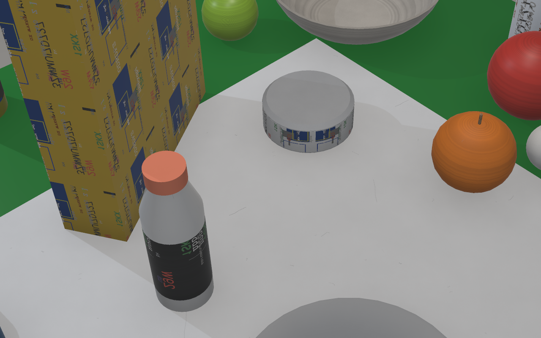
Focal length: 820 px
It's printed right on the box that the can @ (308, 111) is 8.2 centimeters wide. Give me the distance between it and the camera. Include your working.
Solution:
Physical size ≈ 8.2 cm (from the question)
Opposite edges: (262, 111), (353, 111)
Size in pixels = 353 - 262 = 91 px
Distance from the camera = focal length * physical size / size in pixels = 820 * 8.2 / 91 = 73.9 cm
